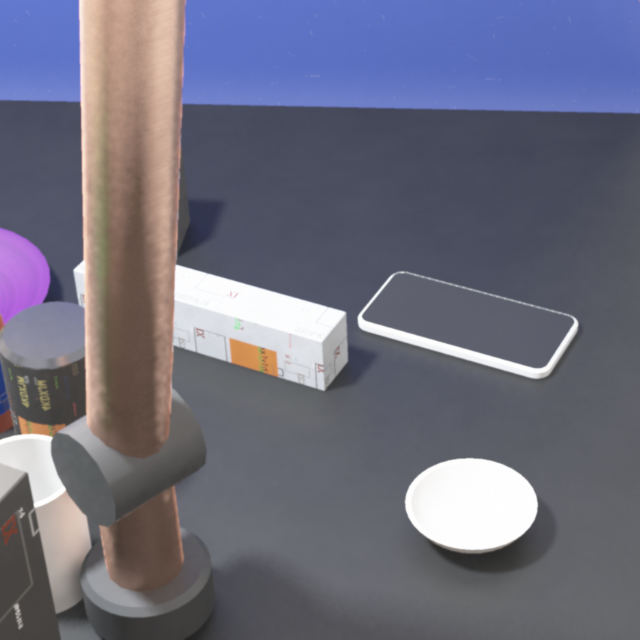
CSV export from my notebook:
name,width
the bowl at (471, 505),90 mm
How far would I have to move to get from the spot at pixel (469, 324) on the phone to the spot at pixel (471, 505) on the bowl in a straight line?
206 mm

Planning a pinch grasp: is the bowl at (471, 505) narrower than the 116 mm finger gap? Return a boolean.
true

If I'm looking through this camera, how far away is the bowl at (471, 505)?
1178 mm

